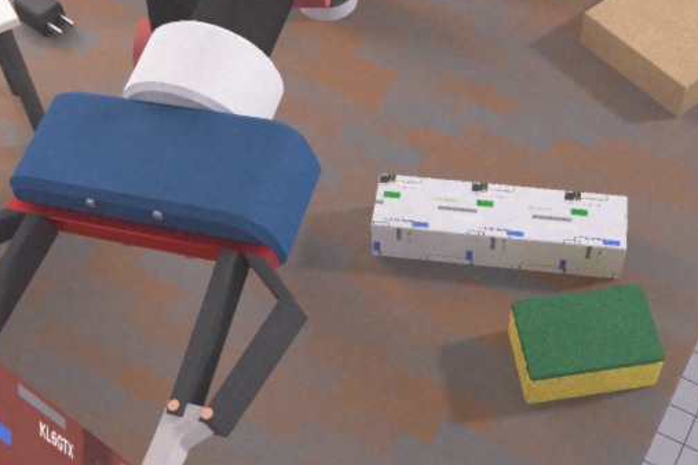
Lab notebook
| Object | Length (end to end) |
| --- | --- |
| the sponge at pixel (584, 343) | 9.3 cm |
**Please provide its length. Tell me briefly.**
It's 9.3 cm long.

